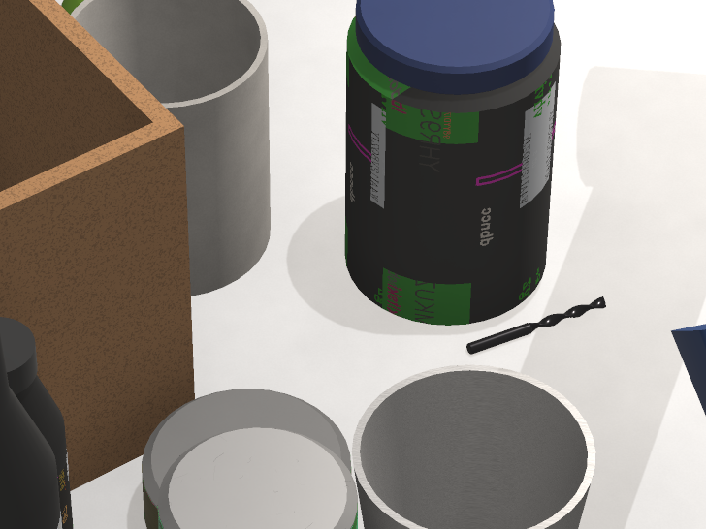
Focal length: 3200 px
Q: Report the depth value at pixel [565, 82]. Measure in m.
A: about 1.52 meters
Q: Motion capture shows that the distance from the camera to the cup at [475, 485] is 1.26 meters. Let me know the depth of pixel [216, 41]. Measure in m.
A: about 1.41 meters
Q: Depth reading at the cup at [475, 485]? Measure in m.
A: 1.26 meters
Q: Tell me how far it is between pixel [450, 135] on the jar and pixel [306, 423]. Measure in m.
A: about 0.13 meters
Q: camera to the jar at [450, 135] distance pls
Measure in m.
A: about 1.32 meters
